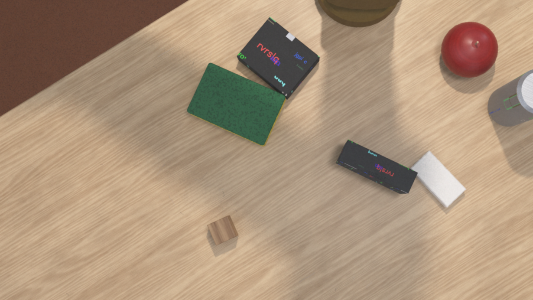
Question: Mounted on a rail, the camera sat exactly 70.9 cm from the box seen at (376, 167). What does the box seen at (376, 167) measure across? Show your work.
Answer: Distance from the camera = 70.9 cm, as given
Opposite edges: (371, 180), (382, 156)
Apparent size = √((382 - 371)² + (180 - 156)²) = 26 px
Focal length ≈ 700 px
Actual size = distance from the camera · apparent size / focal length = 70.9 · 26 / 700 = 2.6 cm
